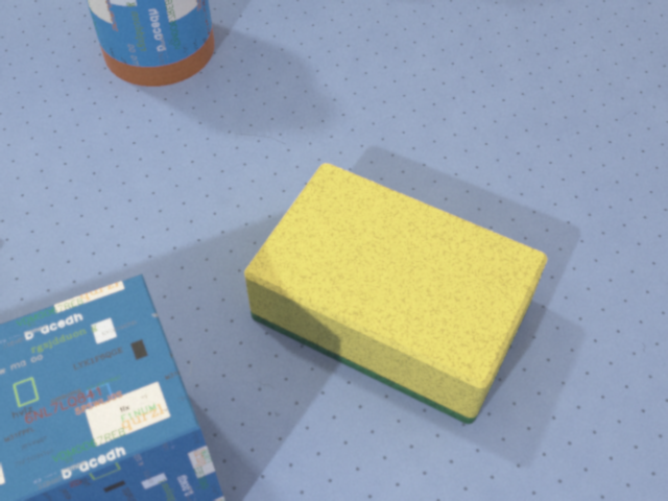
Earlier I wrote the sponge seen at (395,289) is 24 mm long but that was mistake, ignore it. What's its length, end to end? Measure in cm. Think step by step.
Depth ≈ 34.7 cm
Endpoints: (275, 229), (511, 341)
Size in the image = √((511 - 275)² + (341 - 229)²) = 261 px
Focal length ≈ 830 px
Real size = depth · size in the image / focal length = 34.7 · 261 / 830 = 10.9 cm
